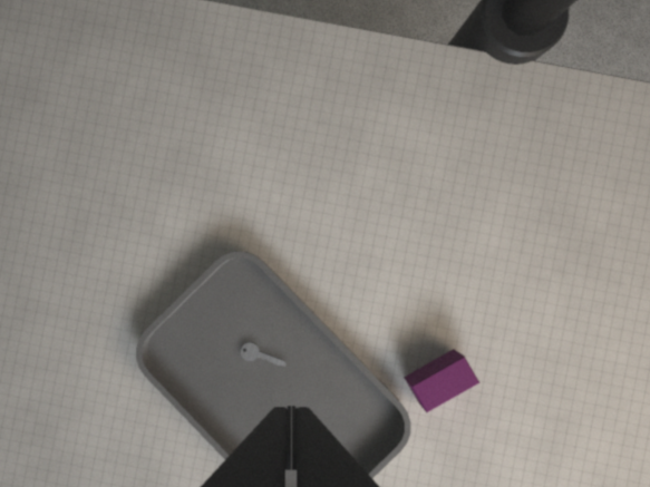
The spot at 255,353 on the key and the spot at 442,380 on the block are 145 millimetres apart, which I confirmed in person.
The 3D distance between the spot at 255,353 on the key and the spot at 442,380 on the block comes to 145 millimetres.
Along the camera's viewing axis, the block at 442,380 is 313 millimetres out.
